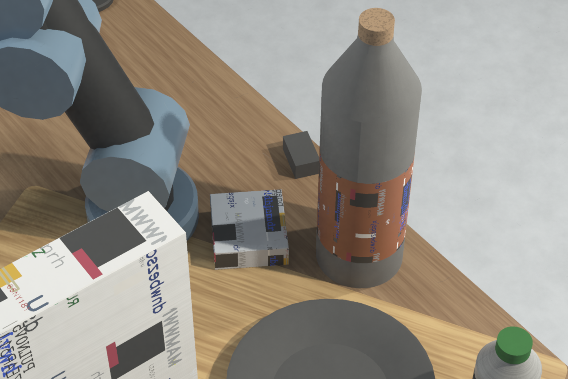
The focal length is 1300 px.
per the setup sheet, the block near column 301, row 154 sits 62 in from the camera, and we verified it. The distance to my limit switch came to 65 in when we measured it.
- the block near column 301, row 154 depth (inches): 62
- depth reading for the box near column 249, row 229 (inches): 58
